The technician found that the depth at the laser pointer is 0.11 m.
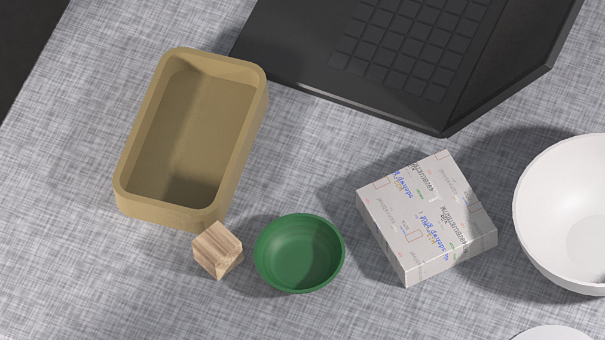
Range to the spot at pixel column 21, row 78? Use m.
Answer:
3.22 m.
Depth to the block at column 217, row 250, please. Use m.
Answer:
2.74 m.
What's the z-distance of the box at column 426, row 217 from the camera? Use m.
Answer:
2.74 m.
